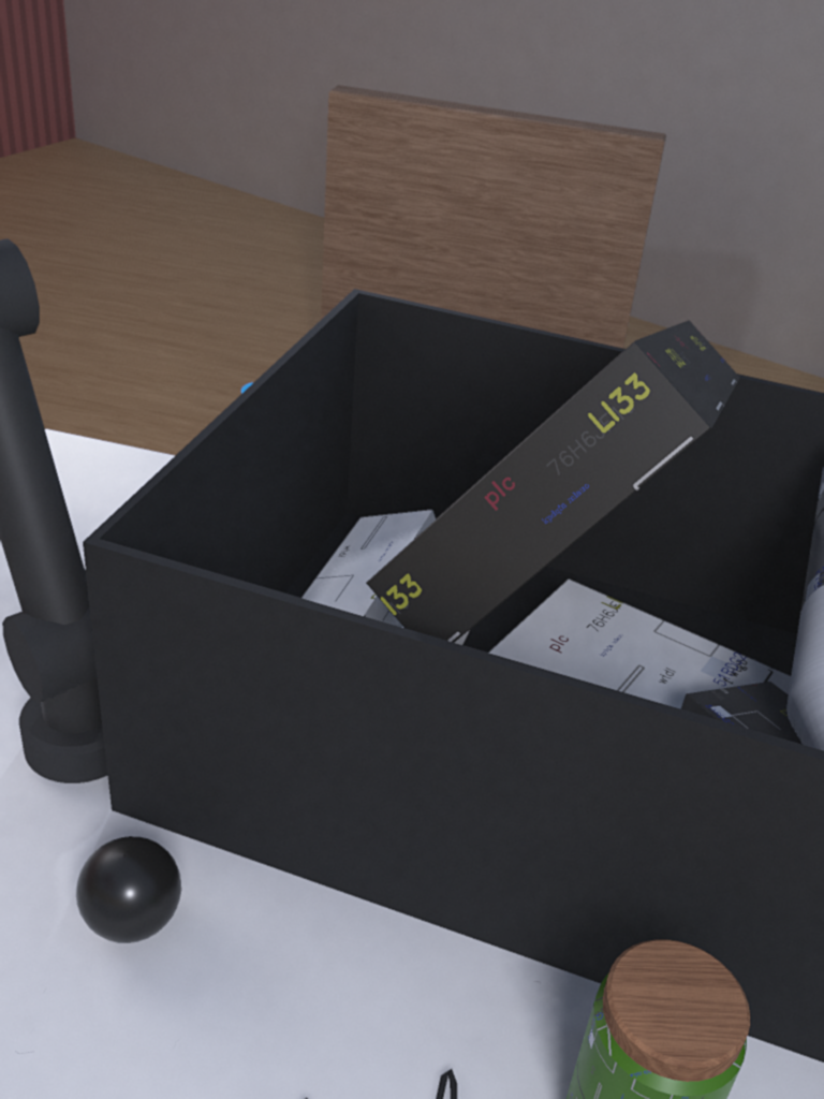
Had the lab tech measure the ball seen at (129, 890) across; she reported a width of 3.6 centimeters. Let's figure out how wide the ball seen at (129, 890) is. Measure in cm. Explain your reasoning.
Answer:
Physical size = 3.6 cm (from the question)
So the width is 3.6 cm.
